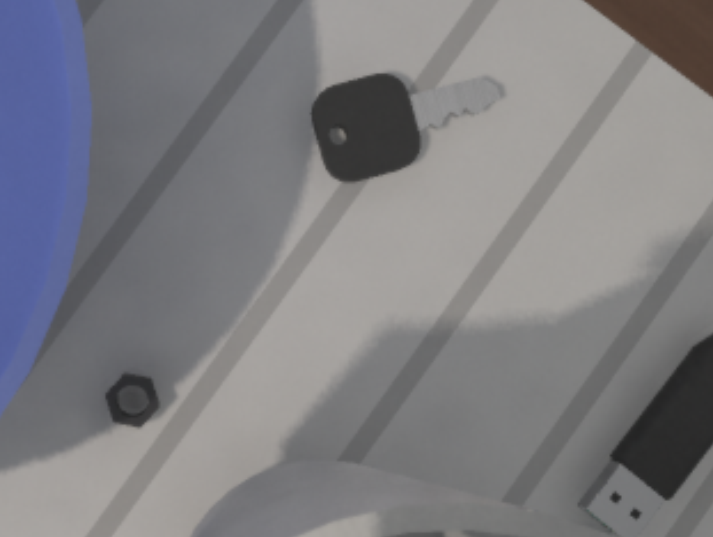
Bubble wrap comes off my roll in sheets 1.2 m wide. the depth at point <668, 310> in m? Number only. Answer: 0.206
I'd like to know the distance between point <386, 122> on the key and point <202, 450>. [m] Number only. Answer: 0.077
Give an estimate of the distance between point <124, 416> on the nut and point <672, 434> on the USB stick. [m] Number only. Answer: 0.111
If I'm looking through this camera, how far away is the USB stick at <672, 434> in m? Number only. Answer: 0.198
